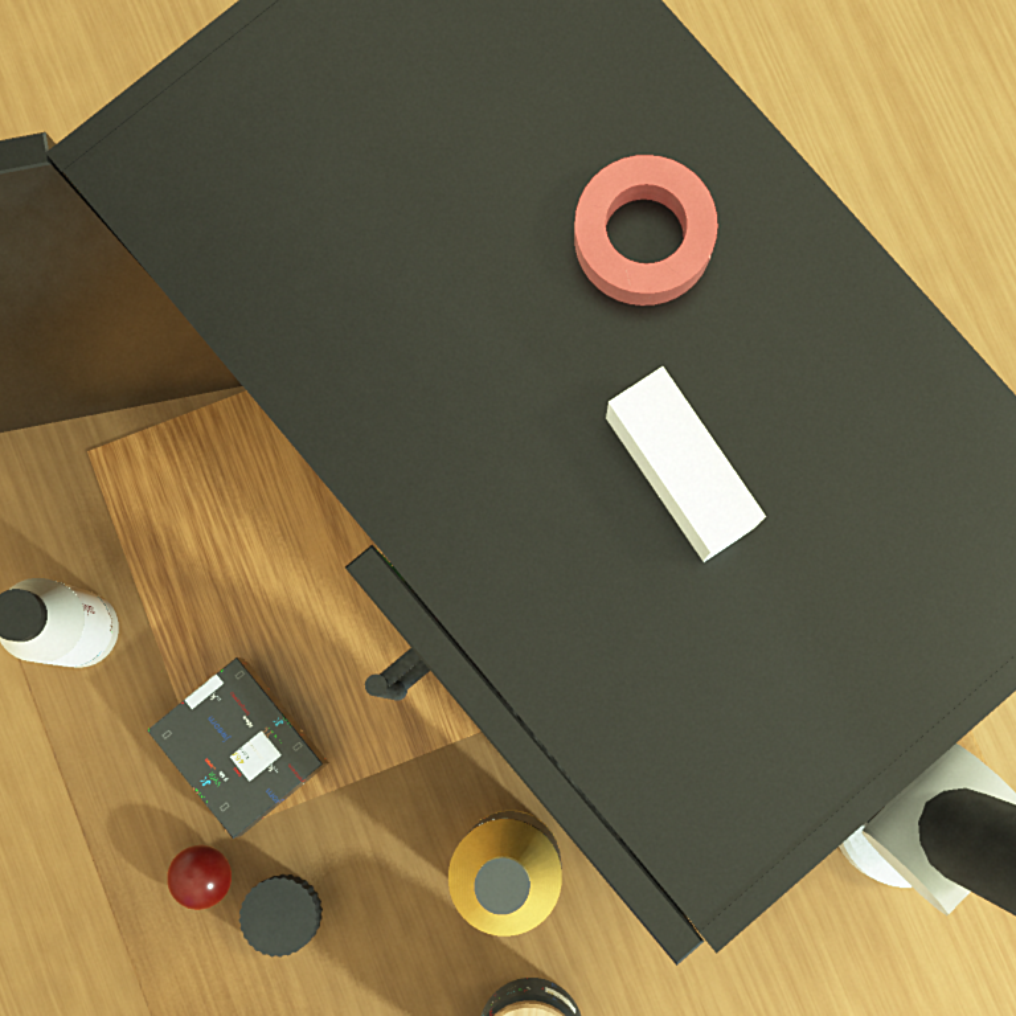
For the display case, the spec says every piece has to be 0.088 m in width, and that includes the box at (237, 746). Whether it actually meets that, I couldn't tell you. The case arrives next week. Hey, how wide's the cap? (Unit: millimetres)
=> 51 mm
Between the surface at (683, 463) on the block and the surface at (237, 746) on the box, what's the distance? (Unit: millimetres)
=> 521 mm
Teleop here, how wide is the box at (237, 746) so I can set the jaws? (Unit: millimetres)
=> 74 mm
